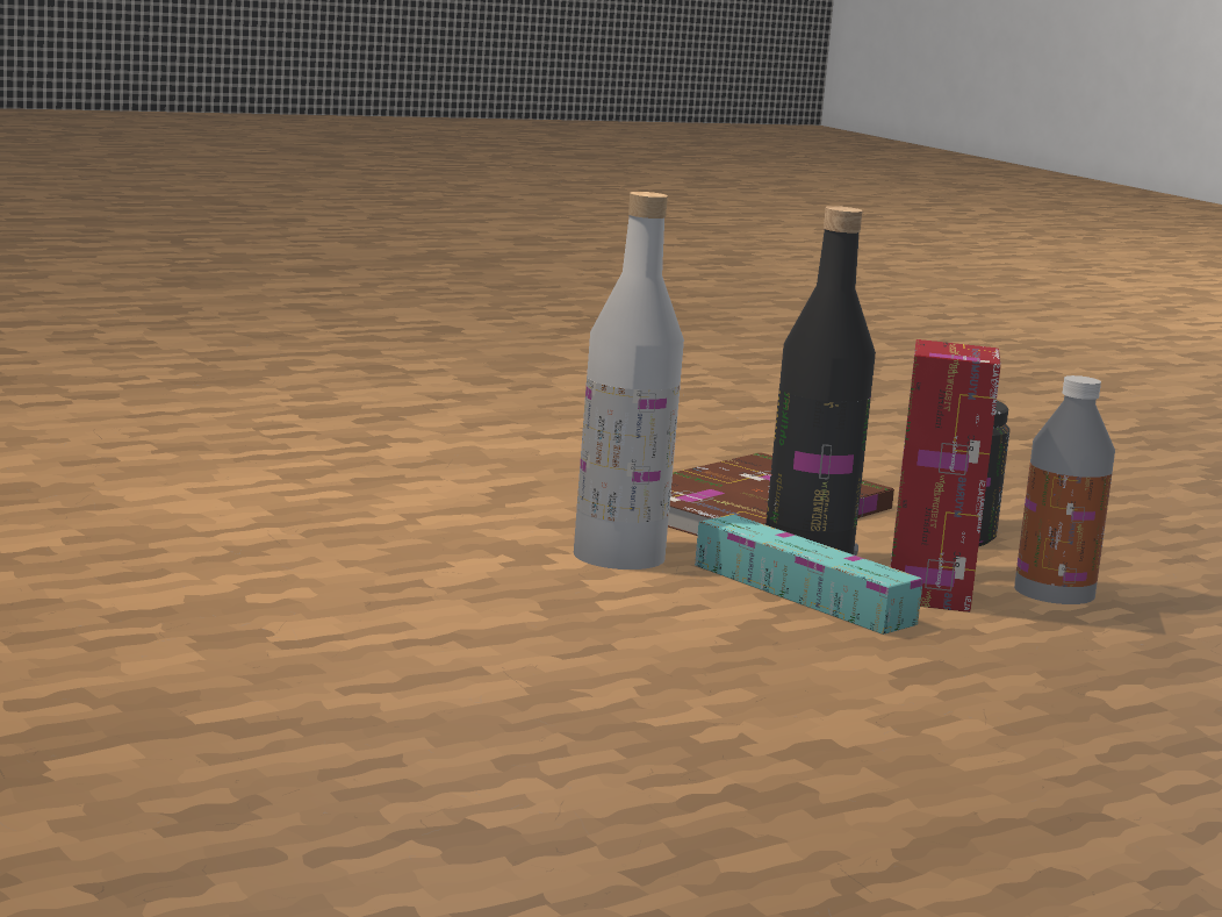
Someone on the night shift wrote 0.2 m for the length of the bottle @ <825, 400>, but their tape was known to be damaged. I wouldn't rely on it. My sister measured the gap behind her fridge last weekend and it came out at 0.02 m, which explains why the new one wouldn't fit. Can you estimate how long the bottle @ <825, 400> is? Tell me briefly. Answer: 0.27 m end to end.
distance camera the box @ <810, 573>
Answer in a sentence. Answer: I'd estimate 1.69 m.
